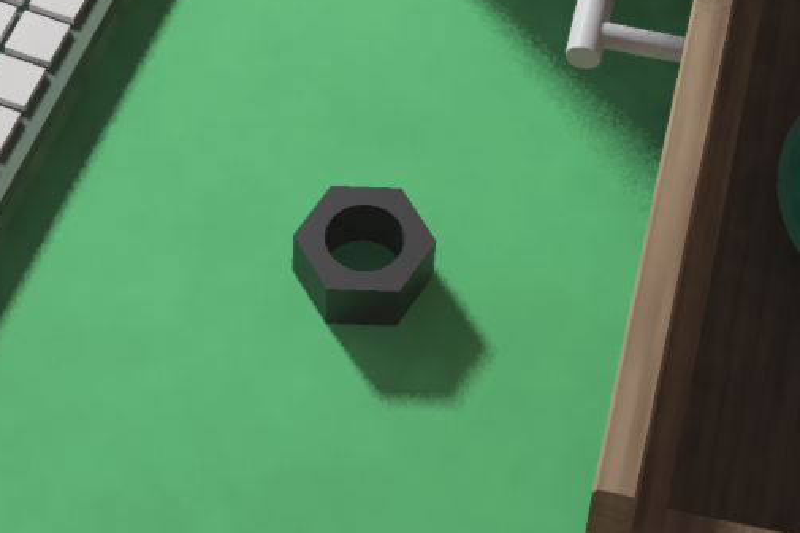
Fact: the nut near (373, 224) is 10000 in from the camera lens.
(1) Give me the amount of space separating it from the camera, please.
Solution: It looks closer to 40 in, so I'd double-check that 10000 in.
